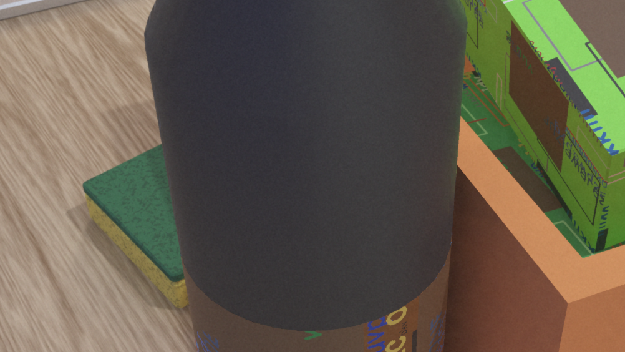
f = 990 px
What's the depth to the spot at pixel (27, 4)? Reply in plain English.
Measured from the camera, the spot at pixel (27, 4) is 72.4 cm away.
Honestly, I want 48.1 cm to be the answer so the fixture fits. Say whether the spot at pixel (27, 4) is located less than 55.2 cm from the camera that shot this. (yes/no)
No.
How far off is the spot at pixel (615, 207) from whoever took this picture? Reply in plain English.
The camera sees the spot at pixel (615, 207) at a depth of 39.3 cm.
